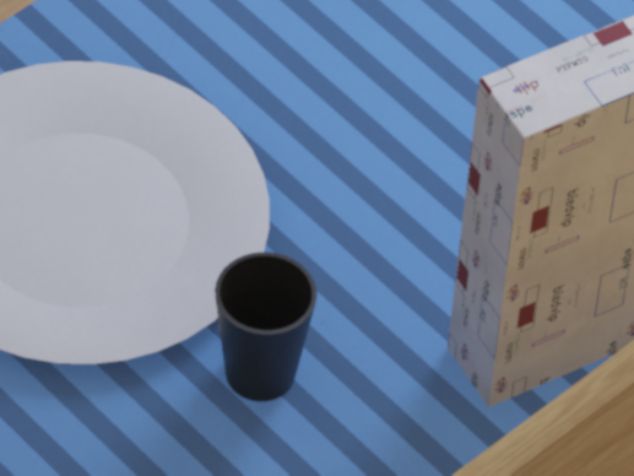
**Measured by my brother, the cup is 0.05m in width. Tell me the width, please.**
0.05m

